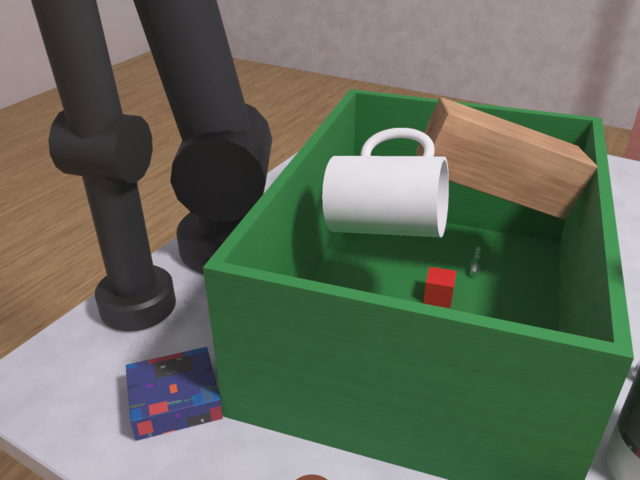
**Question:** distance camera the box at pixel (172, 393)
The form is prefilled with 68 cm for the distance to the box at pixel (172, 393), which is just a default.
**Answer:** 53.9 cm

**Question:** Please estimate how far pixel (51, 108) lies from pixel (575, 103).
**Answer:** 246.7 cm

